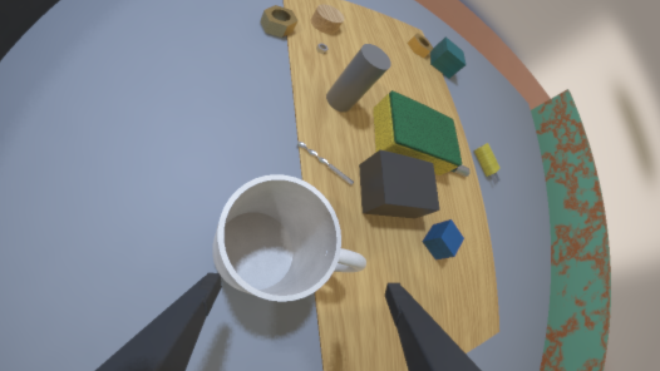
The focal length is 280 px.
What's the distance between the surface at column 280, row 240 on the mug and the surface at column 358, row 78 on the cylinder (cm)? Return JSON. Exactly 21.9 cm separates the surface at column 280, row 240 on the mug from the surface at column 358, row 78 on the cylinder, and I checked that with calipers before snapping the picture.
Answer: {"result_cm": 21.9}
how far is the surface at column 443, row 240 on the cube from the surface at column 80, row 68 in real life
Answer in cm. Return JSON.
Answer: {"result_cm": 56.3}
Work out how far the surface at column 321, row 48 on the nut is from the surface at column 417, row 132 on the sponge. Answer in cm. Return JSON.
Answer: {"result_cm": 21.3}
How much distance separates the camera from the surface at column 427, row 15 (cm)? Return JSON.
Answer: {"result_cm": 70.2}
